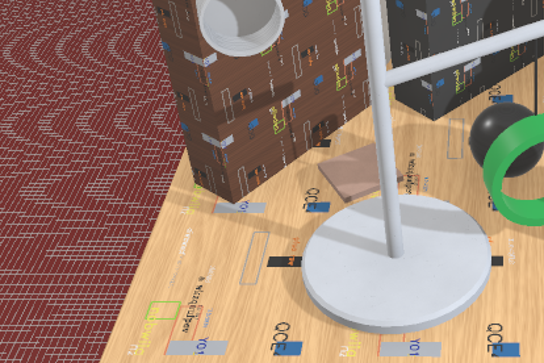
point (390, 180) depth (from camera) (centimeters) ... 79
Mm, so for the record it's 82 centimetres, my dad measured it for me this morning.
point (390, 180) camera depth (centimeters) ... 82
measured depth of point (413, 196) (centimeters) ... 93
